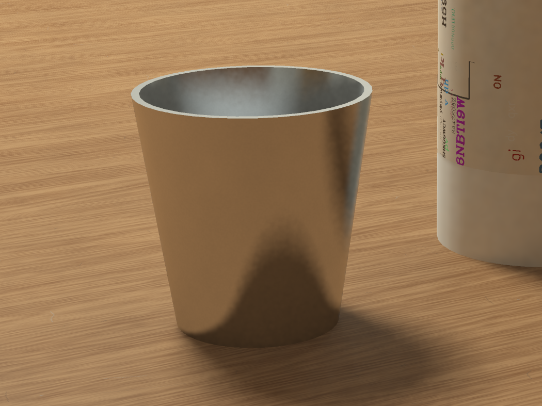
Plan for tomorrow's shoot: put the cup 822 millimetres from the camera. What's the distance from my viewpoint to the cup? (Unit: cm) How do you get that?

Actual size ~ 7.4 cm
Endpoints: (153, 206), (355, 206)
Size in pixels = 355 - 153 = 202 px
Focal length ~ 1680 px
Distance from the camera = focal length * actual size / size in pixels = 1680 * 7.4 / 202 = 61.5 cm
